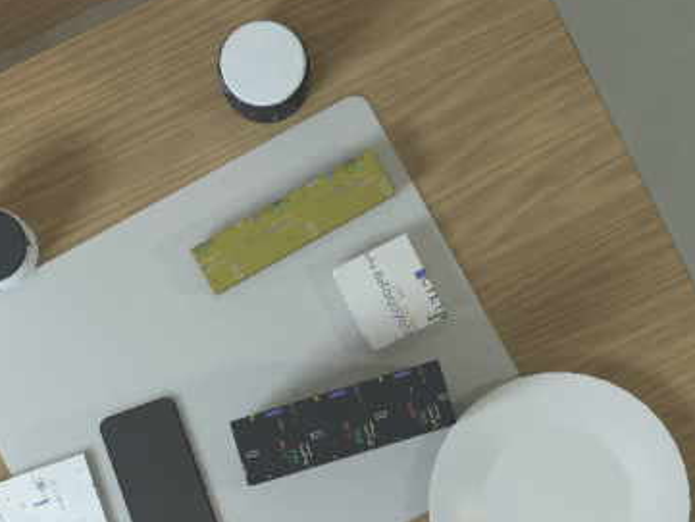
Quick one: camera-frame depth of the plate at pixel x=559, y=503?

313 centimeters

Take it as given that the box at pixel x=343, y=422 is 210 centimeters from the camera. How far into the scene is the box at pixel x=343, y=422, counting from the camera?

210 centimeters

